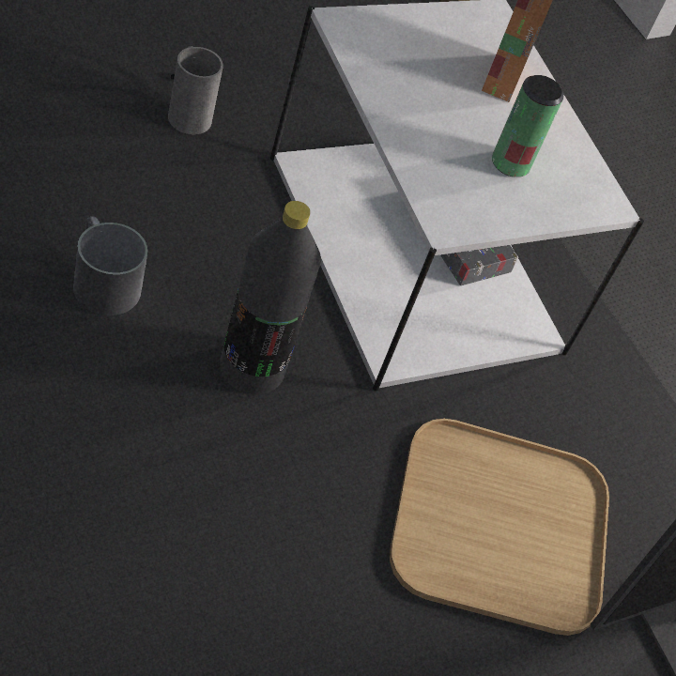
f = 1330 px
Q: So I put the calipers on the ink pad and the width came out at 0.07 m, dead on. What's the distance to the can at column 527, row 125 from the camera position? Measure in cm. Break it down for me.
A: Physical size ≈ 5.1 cm
Opposite edges: (508, 117), (545, 134)
Size in pixels = √((545 − 508)² + (134 − 117)²) = 41 px
Distance = focal length × physical size ÷ size in pixels = 1330 × 5.1 ÷ 41 = 165.4 cm
